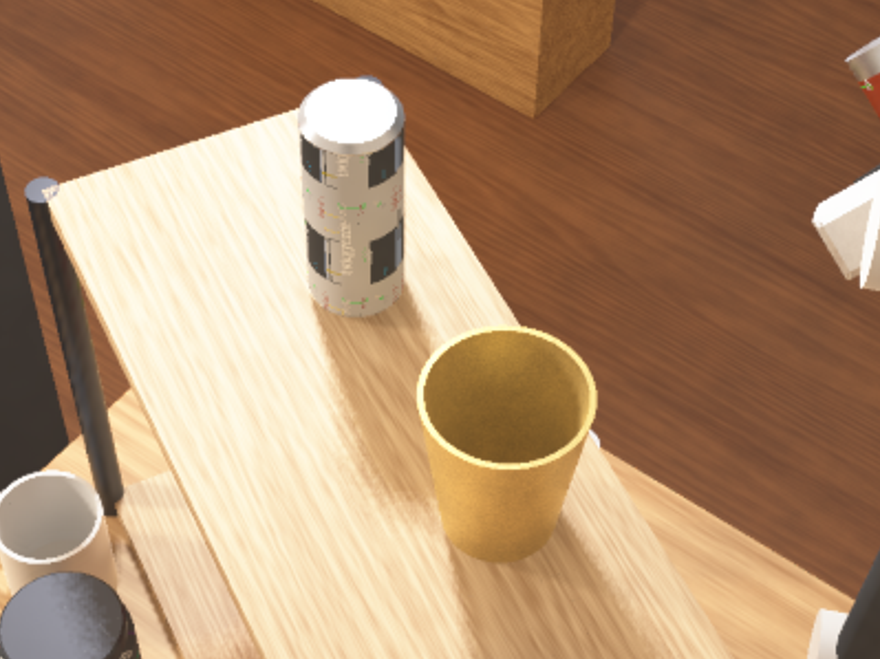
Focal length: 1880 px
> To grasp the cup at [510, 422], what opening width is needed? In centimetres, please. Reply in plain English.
The span of the cup at [510, 422] from edge to edge is 8 centimeters.
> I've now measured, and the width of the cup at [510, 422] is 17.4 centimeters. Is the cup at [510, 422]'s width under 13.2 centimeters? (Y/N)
N
